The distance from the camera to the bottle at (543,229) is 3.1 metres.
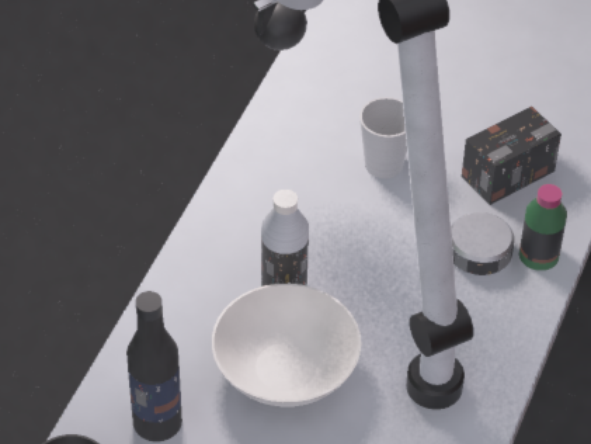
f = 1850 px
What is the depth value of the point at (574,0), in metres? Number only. 3.6
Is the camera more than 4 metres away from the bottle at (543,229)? Nope
